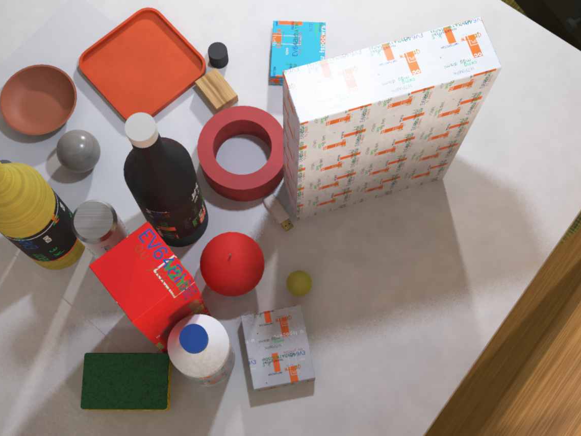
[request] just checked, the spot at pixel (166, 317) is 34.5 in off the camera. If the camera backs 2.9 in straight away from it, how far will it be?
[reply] That comes to 37.4 in.
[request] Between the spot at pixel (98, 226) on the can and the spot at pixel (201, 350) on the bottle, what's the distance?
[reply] Straight-line distance, the spot at pixel (98, 226) on the can to the spot at pixel (201, 350) on the bottle: 7.5 in.
